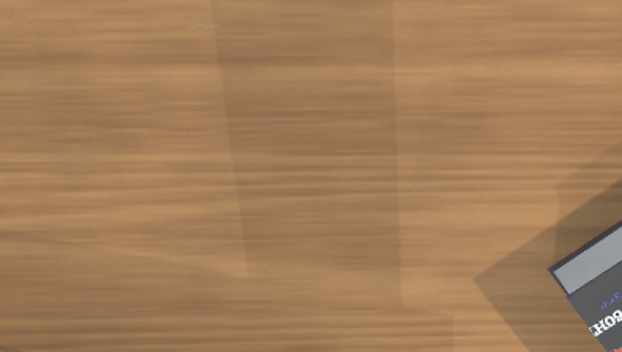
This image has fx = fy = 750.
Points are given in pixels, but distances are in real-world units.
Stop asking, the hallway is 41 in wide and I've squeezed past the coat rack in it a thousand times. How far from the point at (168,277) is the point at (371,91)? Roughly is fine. Straight line: 4 in.
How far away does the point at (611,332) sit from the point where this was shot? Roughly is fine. Its depth is about 11 in.
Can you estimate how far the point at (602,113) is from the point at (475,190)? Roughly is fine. Looks like 2 in.
